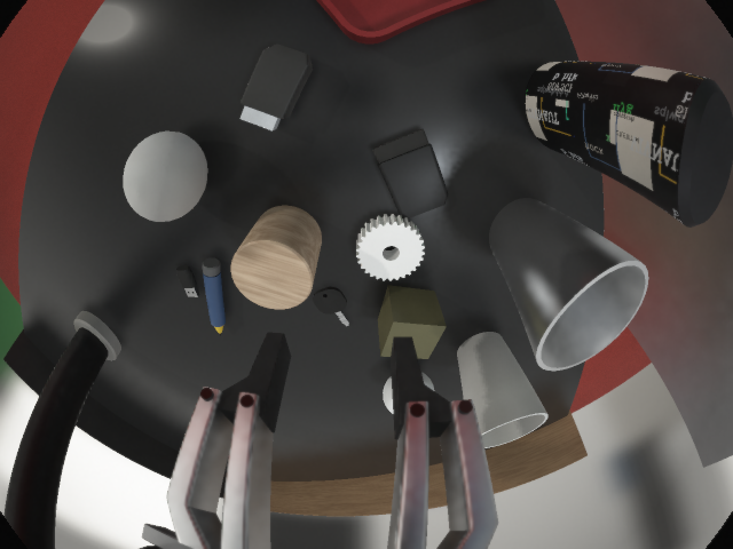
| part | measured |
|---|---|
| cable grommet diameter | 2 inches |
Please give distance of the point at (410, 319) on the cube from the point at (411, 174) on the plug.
Just about 3.9 inches.
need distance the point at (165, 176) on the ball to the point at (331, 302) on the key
Close to 6.2 inches.
